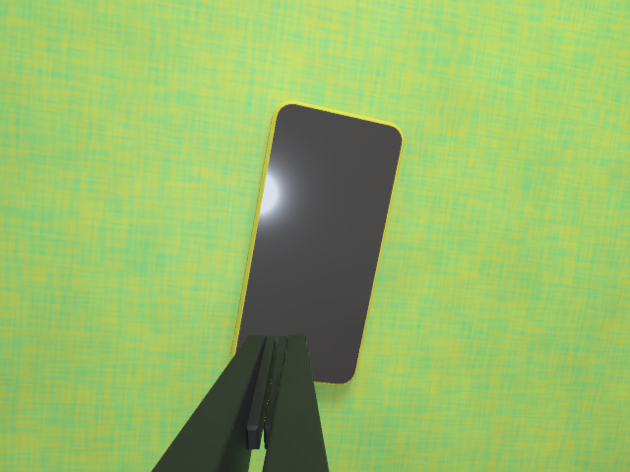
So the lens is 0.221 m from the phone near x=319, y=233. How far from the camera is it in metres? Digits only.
0.221
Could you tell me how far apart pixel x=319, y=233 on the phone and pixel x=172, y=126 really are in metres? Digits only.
0.089
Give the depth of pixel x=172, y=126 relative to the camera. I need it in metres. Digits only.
0.21
